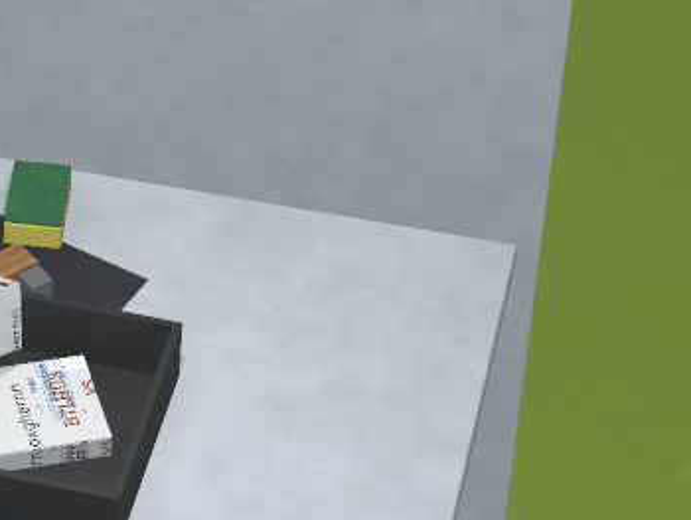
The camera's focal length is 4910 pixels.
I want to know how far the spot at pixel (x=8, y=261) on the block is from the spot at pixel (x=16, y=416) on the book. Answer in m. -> 0.23
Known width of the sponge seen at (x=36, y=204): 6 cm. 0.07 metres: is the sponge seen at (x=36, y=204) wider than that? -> no
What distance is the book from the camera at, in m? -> 4.76
